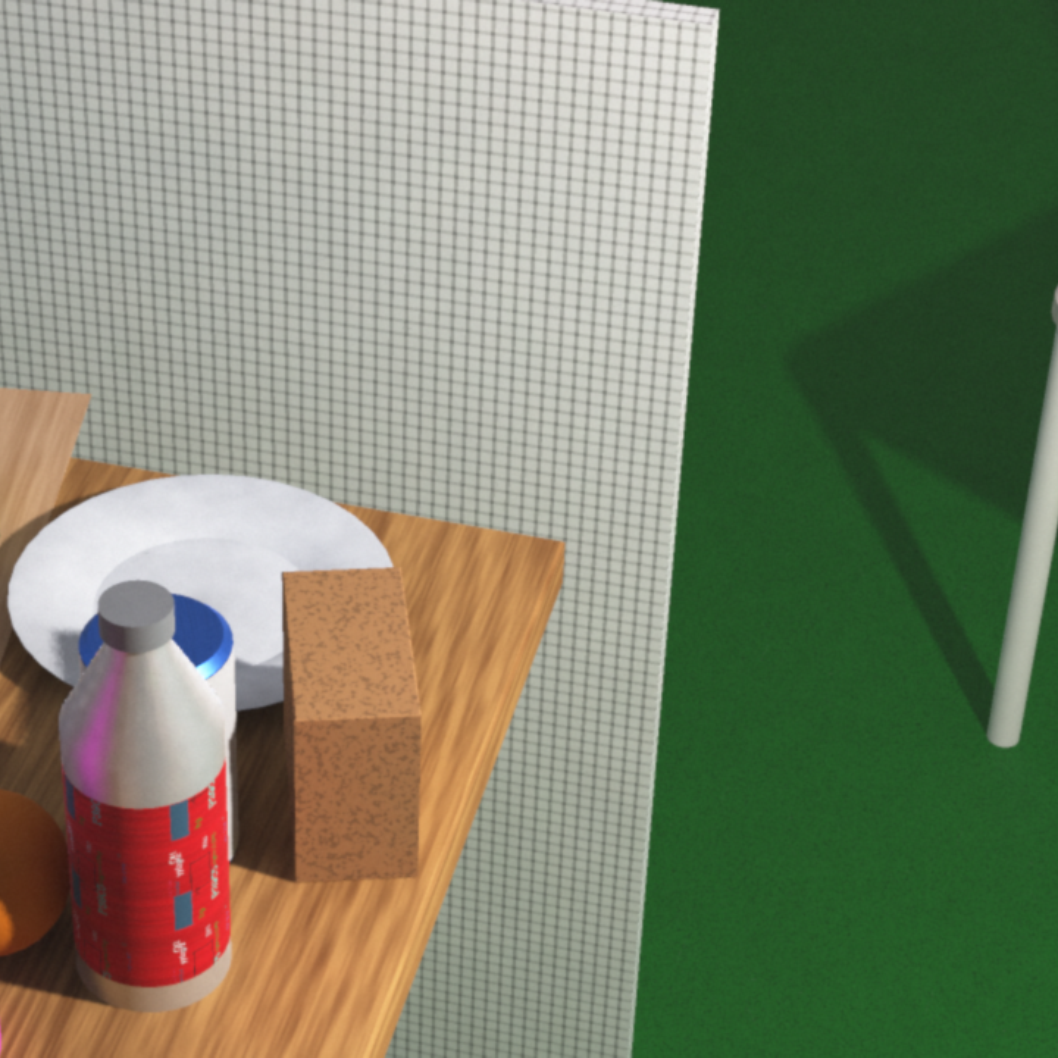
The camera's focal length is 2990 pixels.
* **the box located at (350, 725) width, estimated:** 0.2 ft
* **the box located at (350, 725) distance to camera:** 4.2 ft
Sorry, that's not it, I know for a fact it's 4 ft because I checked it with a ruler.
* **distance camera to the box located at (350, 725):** 4 ft
